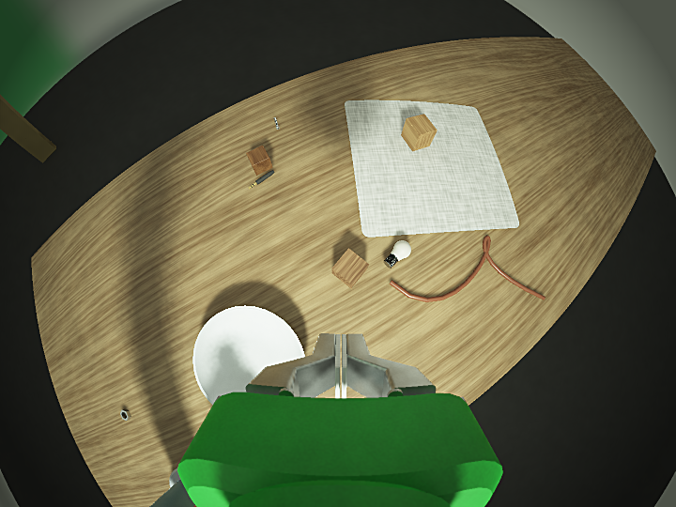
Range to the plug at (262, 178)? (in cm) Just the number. 37.8
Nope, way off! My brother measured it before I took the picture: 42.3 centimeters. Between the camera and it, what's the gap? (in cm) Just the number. 42.3
